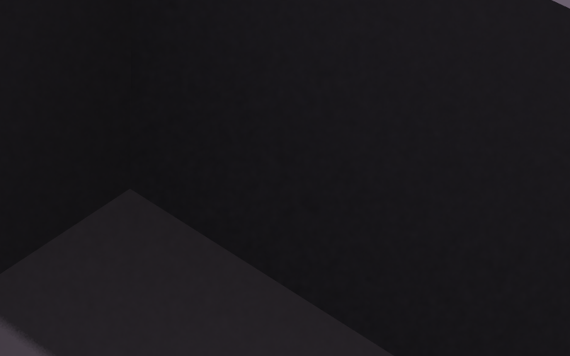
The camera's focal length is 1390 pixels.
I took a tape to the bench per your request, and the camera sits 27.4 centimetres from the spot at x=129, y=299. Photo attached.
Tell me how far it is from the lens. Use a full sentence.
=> Relative to the camera, the spot at x=129, y=299 sits at a depth of 27.4 centimetres.
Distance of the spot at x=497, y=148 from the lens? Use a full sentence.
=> The camera sees the spot at x=497, y=148 at a depth of 22.5 centimetres.
